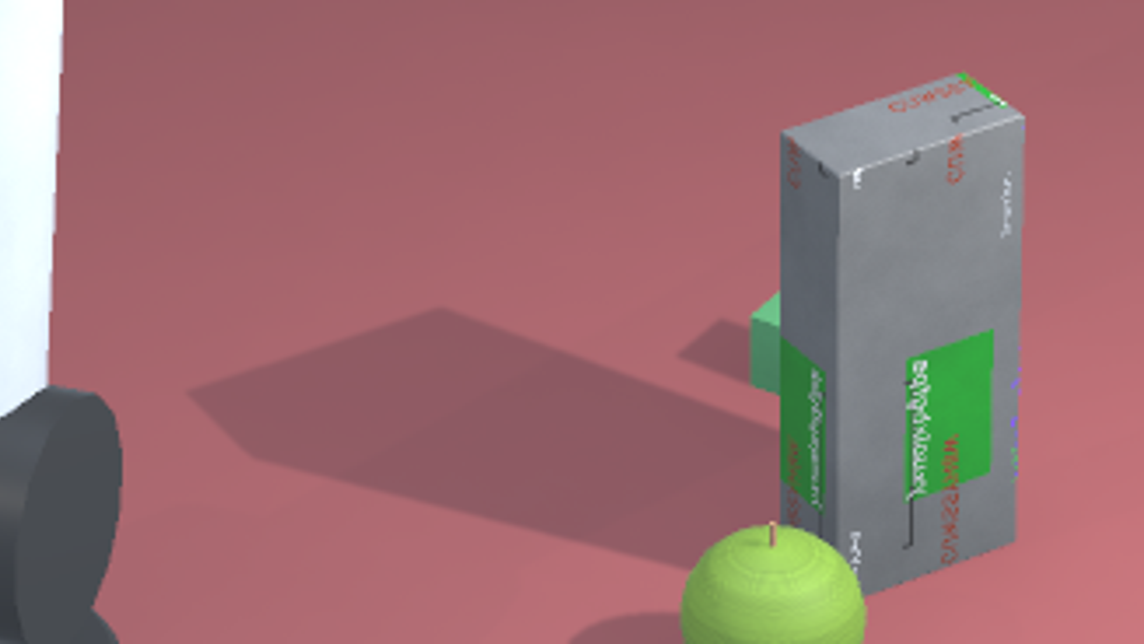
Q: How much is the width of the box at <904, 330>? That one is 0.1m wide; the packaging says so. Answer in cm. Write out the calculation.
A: Real span ≈ 10.0 cm (given)
No estimate is needed, so the answer is 10.0 cm.
